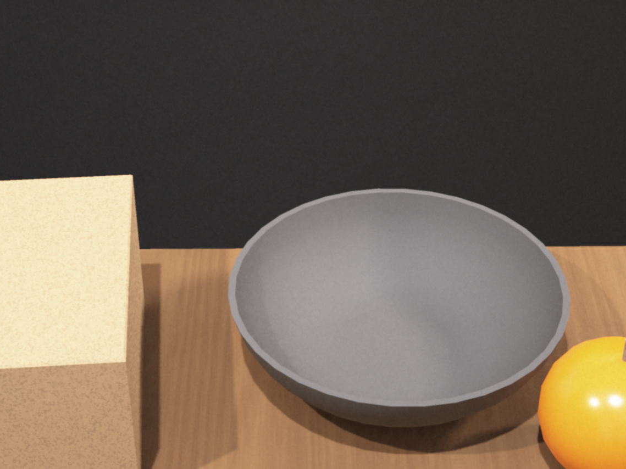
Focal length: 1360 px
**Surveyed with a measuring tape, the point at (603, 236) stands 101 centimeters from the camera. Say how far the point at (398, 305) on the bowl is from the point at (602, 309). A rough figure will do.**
10 centimeters

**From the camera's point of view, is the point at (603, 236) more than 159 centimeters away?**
no

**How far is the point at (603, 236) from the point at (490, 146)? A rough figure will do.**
12 centimeters

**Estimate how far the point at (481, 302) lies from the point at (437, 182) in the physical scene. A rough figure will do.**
36 centimeters

